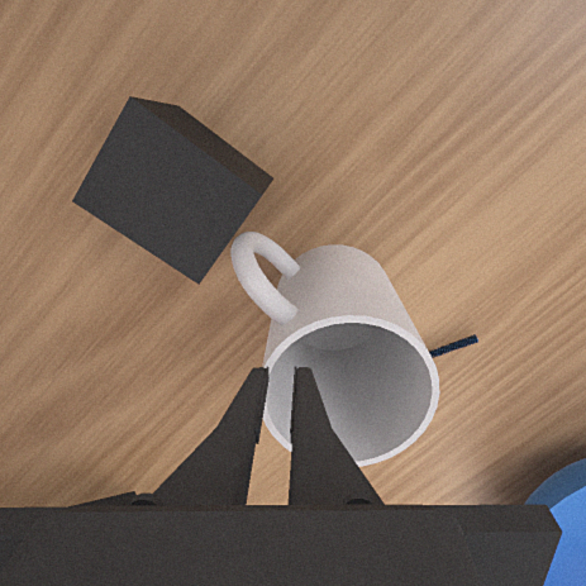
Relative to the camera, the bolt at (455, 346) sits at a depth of 256 millimetres.
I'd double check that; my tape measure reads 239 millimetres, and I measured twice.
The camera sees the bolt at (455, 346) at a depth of 239 millimetres.
